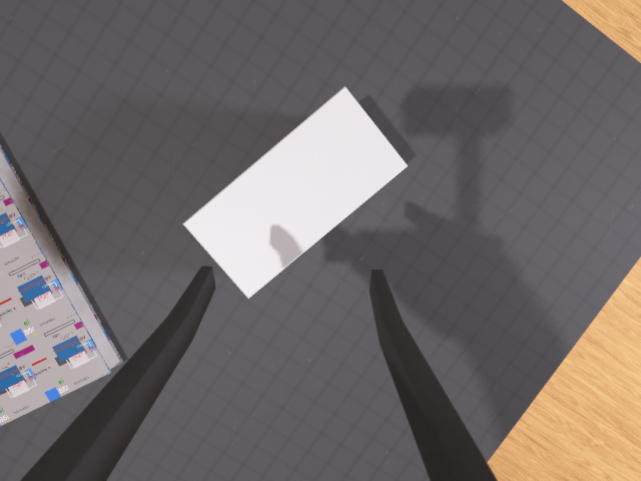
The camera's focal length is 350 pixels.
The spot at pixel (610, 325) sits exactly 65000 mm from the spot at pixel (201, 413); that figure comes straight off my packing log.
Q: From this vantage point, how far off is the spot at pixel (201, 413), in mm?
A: around 283 mm
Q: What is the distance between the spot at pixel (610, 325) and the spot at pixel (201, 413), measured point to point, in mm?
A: That 65000 mm doesn't fit this picture. I'd estimate 1097 mm.
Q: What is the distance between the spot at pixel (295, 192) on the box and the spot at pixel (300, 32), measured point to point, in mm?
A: around 144 mm
